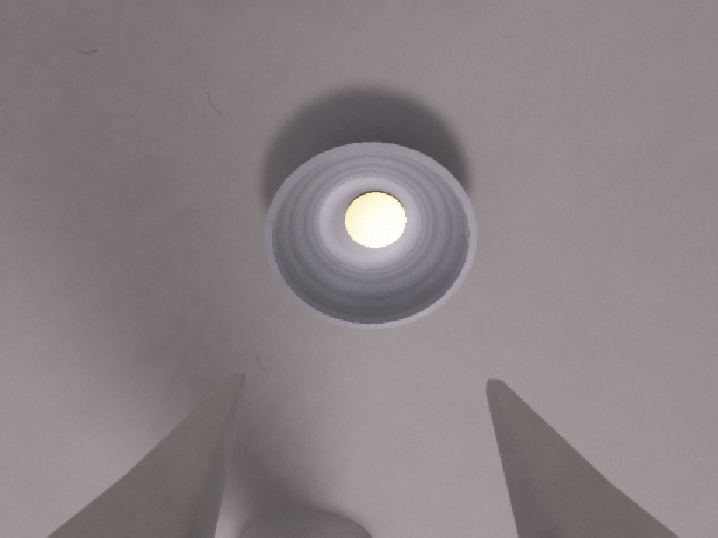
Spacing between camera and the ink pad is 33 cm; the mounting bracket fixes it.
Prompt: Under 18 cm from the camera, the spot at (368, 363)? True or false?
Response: false

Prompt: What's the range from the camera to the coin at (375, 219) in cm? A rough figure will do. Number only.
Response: 22

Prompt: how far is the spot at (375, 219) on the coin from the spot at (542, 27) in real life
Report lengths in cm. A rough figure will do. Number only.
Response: 9

